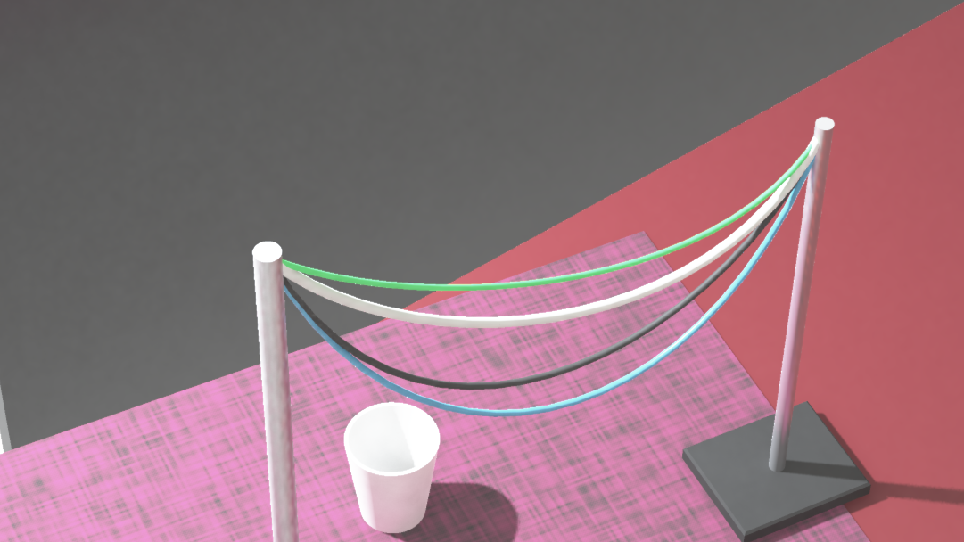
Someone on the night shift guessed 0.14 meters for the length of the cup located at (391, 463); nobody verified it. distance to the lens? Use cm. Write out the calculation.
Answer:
Physical size ≈ 10.2 cm
Edge pixels: (391, 403), (391, 532)
Size in pixels = 532 − 403 = 129 px
Focal length ≈ 2780 px
Distance from the camera = focal length × physical size ÷ size in pixels = 2780 × 10.2 ÷ 129 = 219.8 cm
